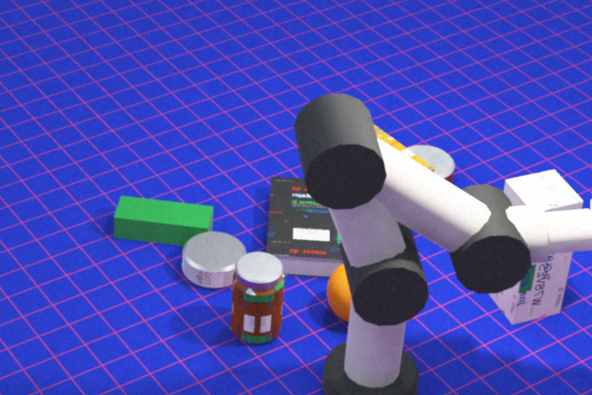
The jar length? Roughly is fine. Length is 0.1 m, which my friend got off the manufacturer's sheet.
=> It's 0.1 m.
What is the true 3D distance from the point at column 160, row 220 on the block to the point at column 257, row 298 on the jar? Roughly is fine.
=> 0.2 m
